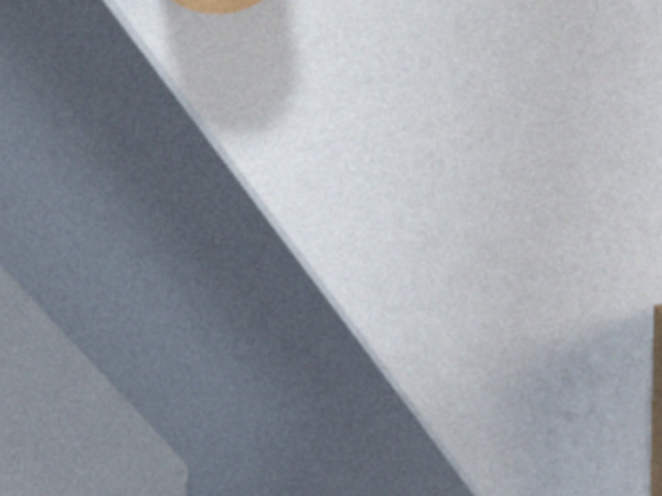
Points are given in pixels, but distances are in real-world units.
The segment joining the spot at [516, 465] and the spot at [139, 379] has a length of 0.743 m.
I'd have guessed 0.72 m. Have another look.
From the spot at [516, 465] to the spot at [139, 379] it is 0.743 m.
